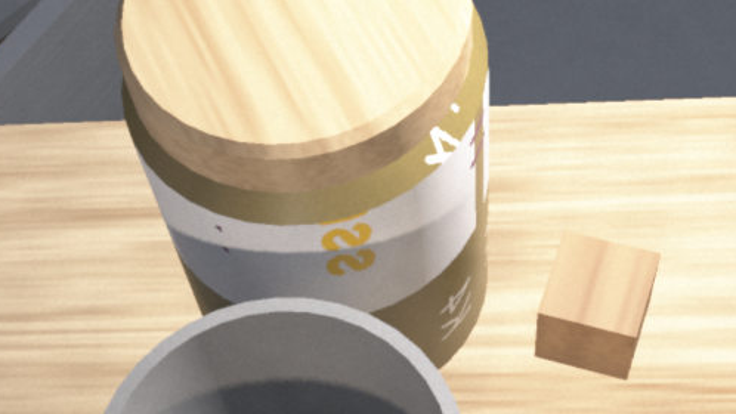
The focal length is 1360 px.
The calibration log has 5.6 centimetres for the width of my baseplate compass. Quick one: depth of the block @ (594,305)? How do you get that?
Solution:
Real span ~ 2.4 cm
Opposite edges: (544, 291), (644, 317)
Span in the image = sqrt((644 - 544)**2 + (317 - 291)**2) = 103 px
Distance = focal length * real span / span in the image = 1360 * 2.4 / 103 = 31.7 cm
